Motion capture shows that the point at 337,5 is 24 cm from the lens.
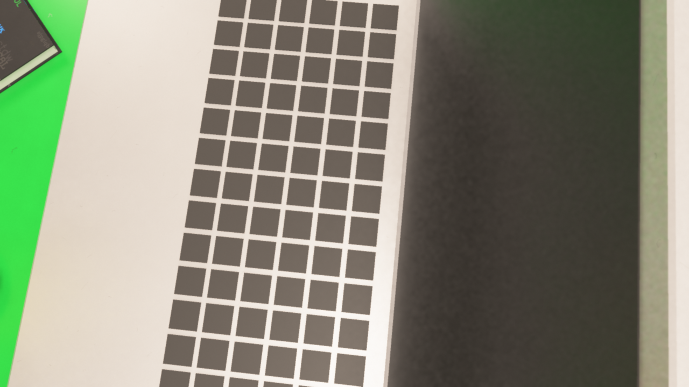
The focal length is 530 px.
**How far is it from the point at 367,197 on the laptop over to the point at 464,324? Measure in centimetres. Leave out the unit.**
8.7

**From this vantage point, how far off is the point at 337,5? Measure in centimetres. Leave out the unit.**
24

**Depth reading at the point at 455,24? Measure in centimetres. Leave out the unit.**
18.6

